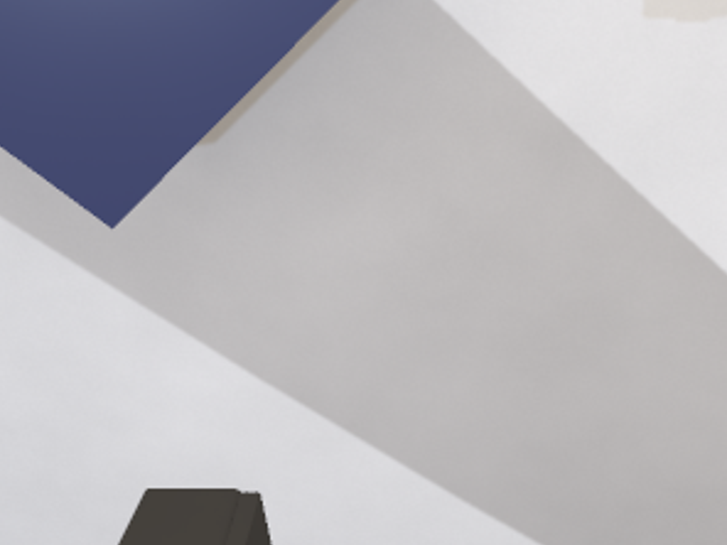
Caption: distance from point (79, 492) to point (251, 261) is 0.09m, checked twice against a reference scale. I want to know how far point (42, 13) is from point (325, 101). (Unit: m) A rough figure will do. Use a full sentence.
The Euclidean distance from point (42, 13) to point (325, 101) measures 0.05m.
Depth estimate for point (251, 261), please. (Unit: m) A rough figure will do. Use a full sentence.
The camera is separated from point (251, 261) by 0.23m.
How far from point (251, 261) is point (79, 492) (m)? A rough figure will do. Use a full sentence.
The segment joining point (79, 492) and point (251, 261) has a length of 0.09m.
